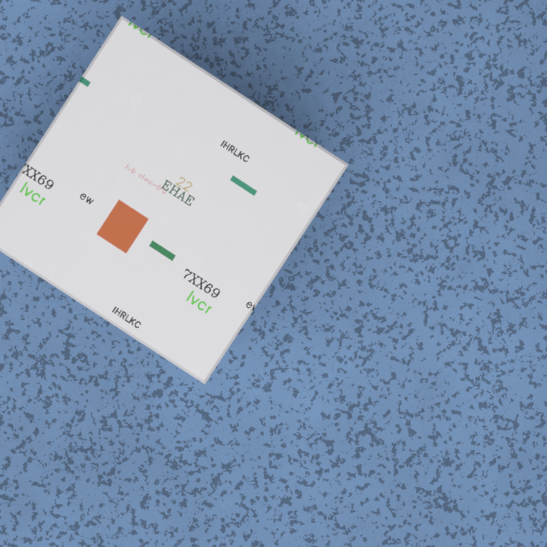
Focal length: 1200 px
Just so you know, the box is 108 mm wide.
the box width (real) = 108 mm
